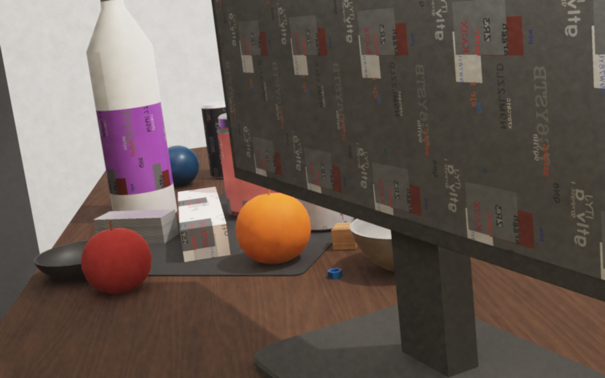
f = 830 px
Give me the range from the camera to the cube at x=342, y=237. approx. 88.7 cm
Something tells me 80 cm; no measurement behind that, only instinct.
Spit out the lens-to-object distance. approx. 88.7 cm
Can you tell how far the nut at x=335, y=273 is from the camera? approx. 80.1 cm
